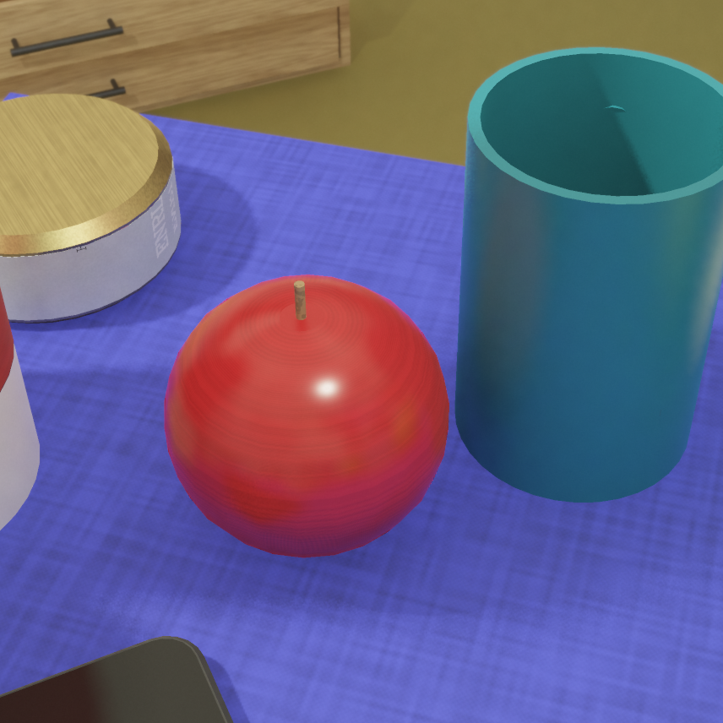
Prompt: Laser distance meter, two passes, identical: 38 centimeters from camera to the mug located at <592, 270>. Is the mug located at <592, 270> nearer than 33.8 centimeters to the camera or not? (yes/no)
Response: No

